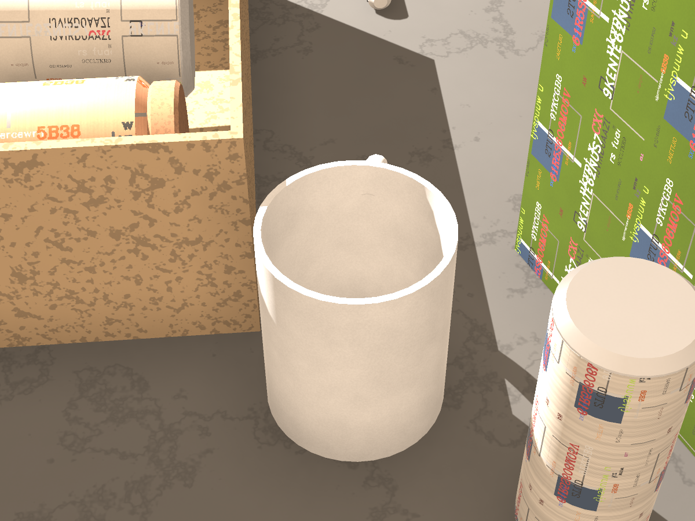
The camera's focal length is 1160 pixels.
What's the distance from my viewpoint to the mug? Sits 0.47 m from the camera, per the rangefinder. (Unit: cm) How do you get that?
Distance = 47.0 cm (your figure)
Answer: 47.0 cm
